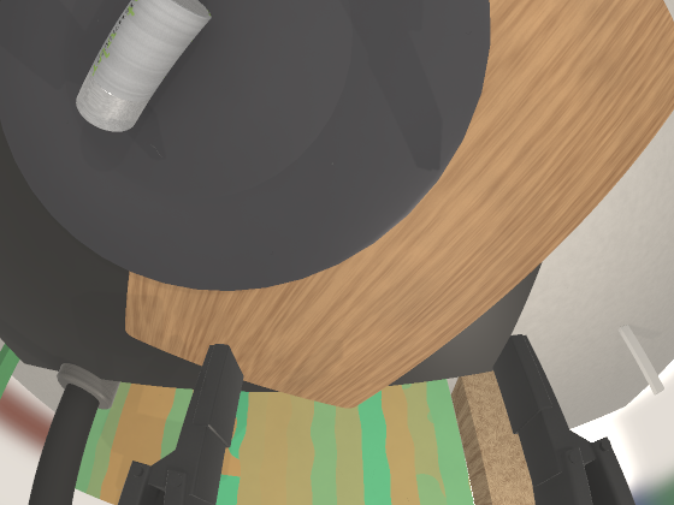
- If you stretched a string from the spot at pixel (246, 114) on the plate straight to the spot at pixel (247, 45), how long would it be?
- Roughly 3.3 cm
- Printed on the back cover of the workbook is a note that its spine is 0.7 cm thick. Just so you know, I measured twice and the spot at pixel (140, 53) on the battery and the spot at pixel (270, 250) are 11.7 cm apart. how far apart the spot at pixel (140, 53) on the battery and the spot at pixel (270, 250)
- 11.7 cm
